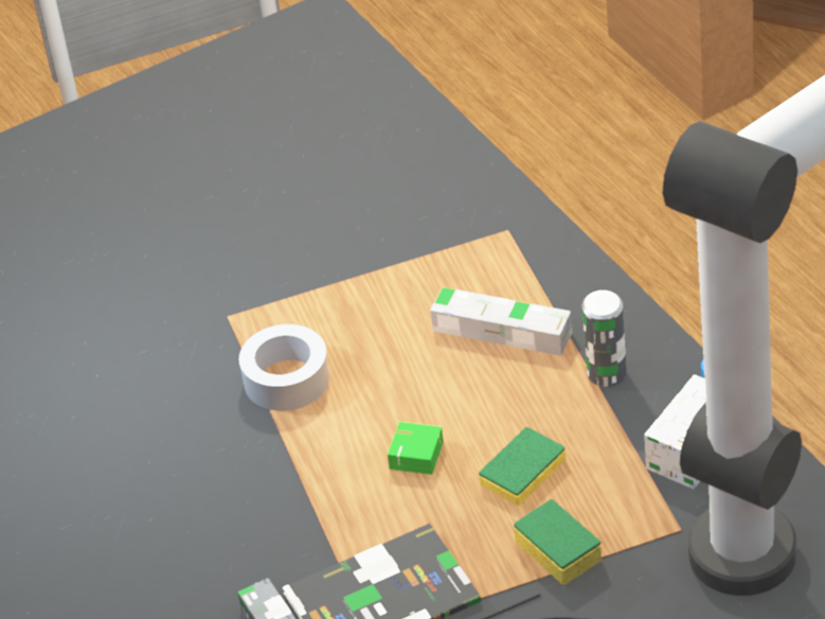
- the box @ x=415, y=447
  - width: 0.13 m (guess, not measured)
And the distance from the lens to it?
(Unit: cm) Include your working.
Real span ≈ 6.4 cm
Endpoints: (391, 445), (439, 451)
Span in pixels = √((439 - 391)² + (451 - 445)²) = 48 px
Focal length ≈ 2780 px
Depth = focal length · real span / span in pixels = 2780 · 6.4 / 48 = 370.7 cm
